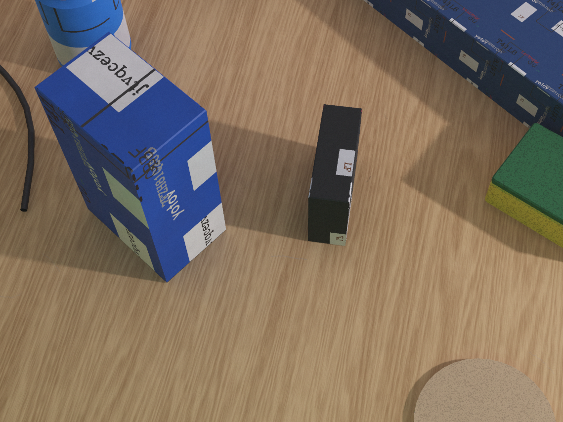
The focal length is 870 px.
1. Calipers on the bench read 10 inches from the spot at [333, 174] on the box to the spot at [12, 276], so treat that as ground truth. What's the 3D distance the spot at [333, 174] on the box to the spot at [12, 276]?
10 inches.
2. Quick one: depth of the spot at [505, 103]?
About 28 inches.
